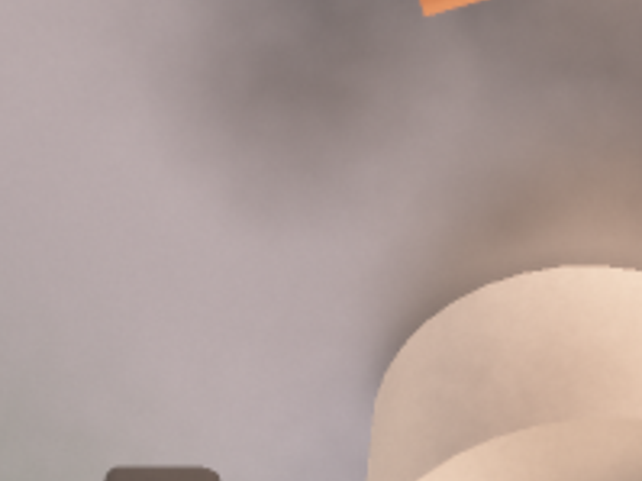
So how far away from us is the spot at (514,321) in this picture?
~12.3 centimeters
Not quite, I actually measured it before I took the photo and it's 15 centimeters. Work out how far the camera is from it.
15 centimeters
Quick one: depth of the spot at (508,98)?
~14.5 centimeters
